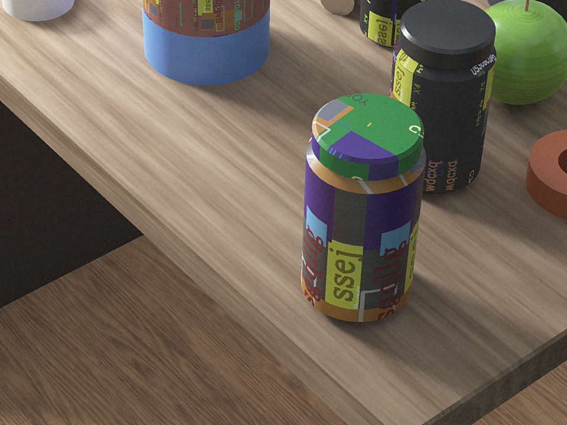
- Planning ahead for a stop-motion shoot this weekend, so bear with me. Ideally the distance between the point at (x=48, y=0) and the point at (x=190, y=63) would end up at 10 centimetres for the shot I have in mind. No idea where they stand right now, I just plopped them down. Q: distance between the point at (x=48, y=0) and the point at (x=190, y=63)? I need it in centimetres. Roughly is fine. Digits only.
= 13
